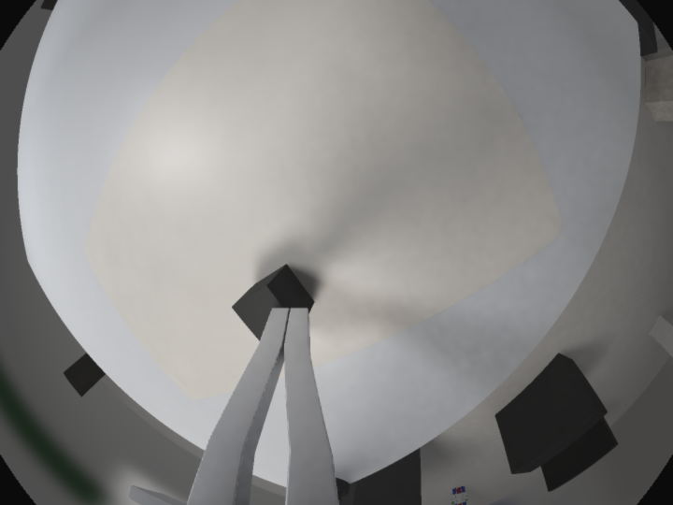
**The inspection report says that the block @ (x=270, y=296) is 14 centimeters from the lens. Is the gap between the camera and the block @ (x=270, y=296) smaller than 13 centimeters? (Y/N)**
N

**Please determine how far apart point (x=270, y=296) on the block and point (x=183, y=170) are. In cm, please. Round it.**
12 centimeters

